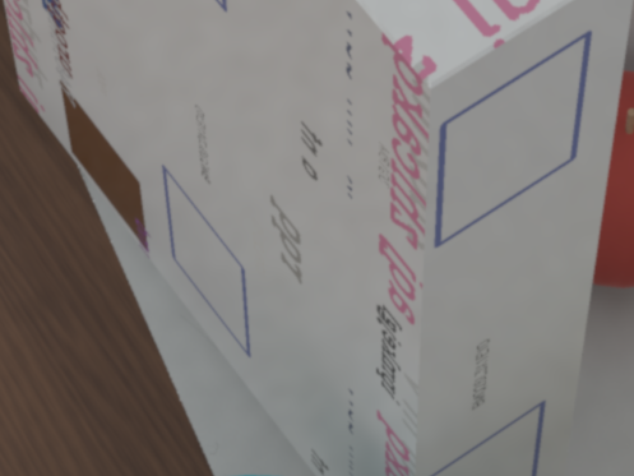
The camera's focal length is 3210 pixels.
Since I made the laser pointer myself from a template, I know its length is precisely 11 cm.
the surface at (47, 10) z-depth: 88 cm.
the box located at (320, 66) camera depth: 69 cm.
